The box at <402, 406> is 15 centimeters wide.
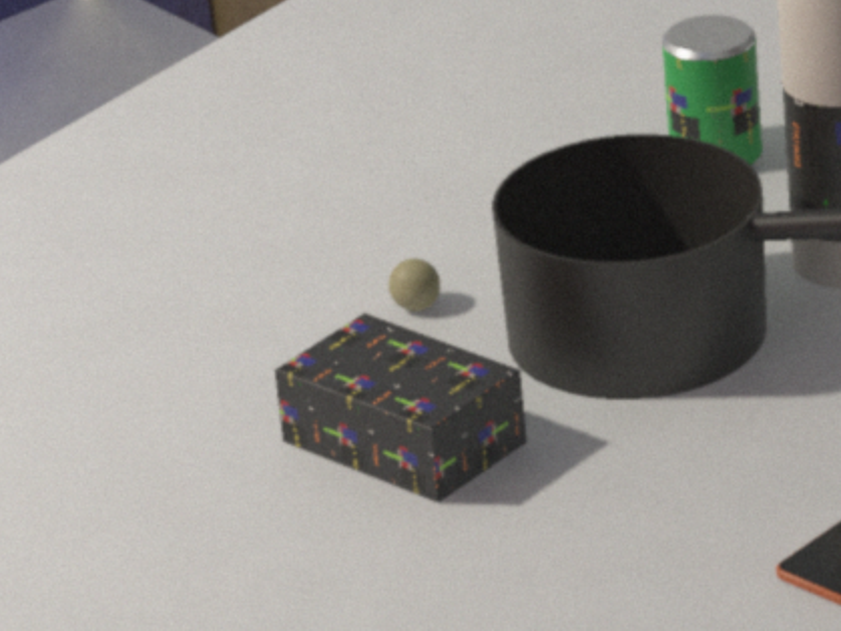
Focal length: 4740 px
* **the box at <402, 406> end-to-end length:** 24 centimeters
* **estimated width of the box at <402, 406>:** 15 centimeters
